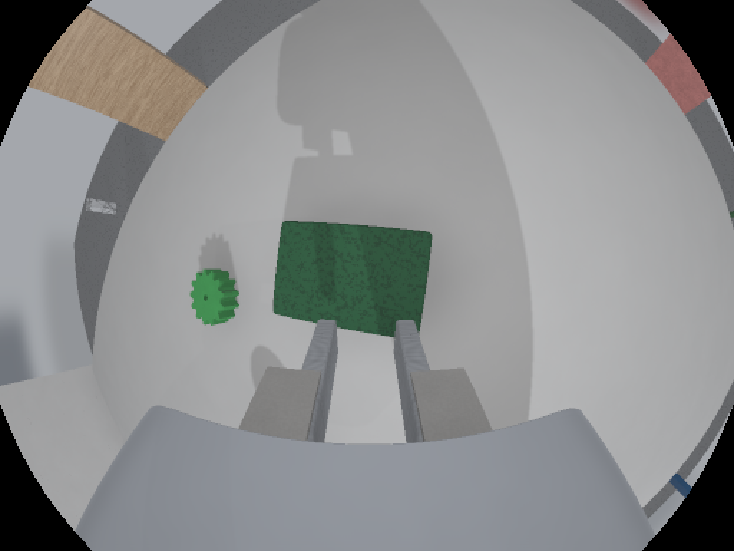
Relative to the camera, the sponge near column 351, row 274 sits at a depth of 125 millimeters.
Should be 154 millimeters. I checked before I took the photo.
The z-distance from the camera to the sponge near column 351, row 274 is 154 millimeters.
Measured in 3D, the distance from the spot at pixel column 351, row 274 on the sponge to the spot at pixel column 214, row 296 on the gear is 150 millimeters.
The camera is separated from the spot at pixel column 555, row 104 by 150 millimeters.
